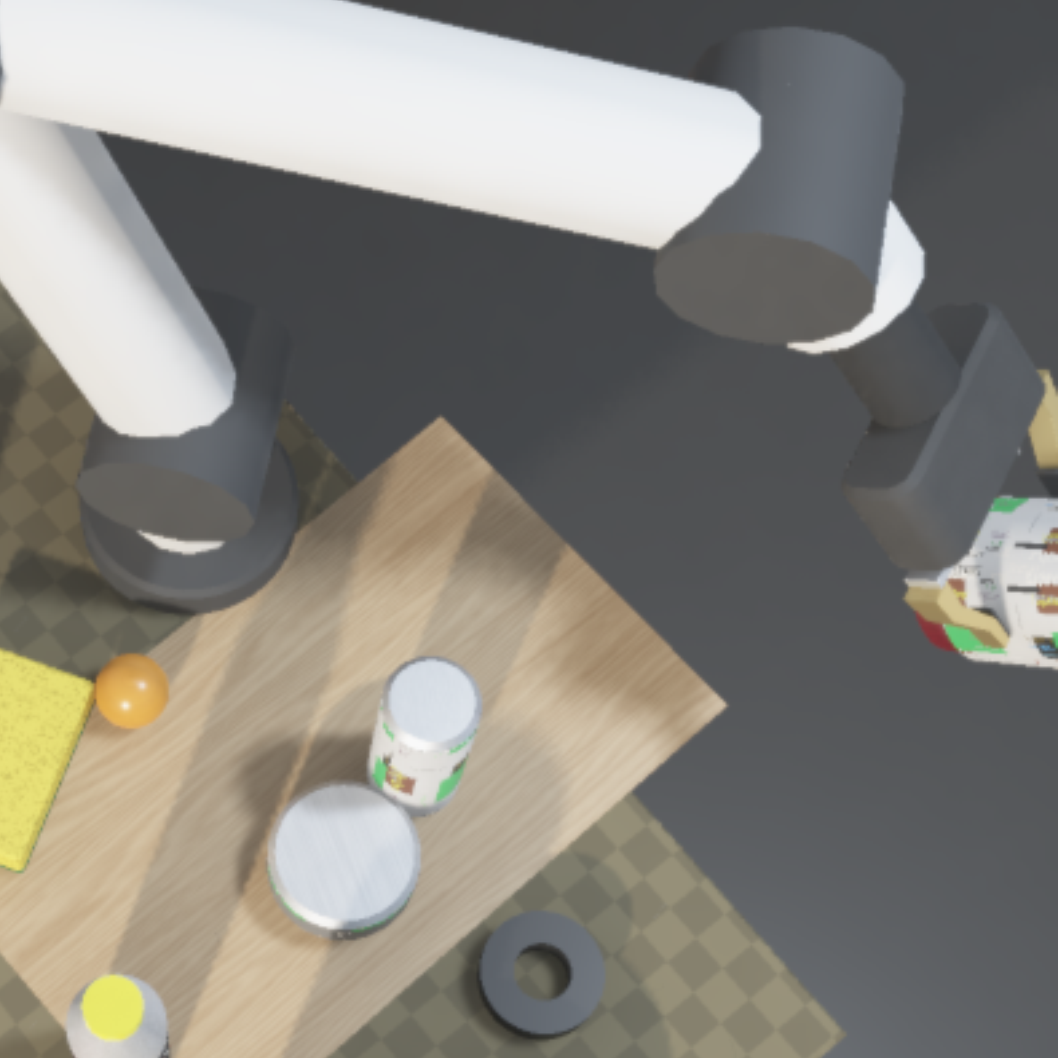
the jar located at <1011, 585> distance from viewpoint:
1.22 metres.
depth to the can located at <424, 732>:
1.26 metres.
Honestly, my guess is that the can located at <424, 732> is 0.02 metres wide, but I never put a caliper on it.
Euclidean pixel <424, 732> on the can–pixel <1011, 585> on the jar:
0.31 metres.
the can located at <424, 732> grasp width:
0.05 metres.
